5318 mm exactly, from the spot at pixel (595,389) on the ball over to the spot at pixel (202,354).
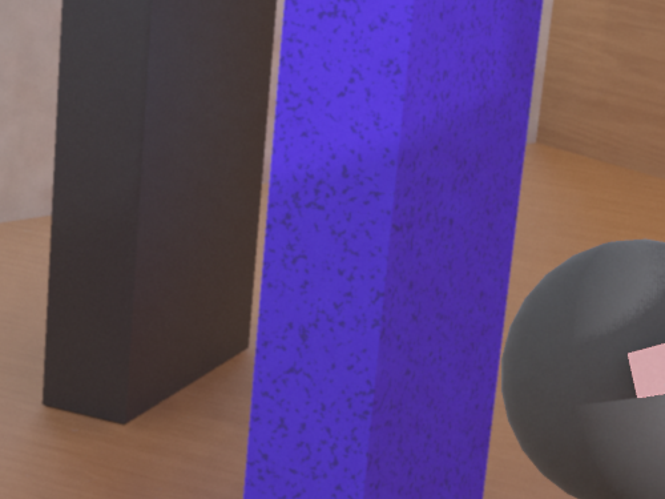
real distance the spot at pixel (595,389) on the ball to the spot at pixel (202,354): 5318 mm
